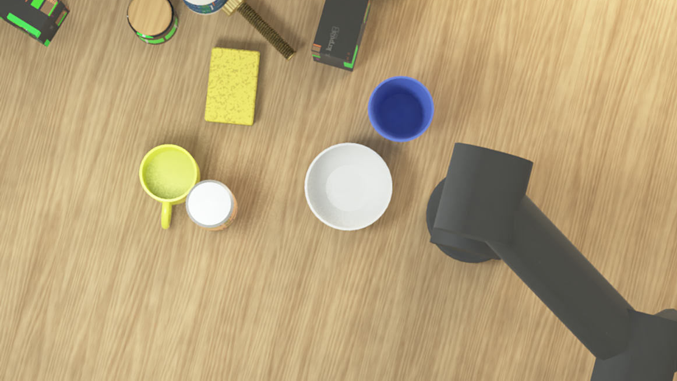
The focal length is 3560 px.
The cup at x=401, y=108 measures 0.09 m across.
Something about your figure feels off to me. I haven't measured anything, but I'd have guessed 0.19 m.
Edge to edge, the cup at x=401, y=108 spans 0.09 m.
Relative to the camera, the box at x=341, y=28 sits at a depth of 4.85 m.
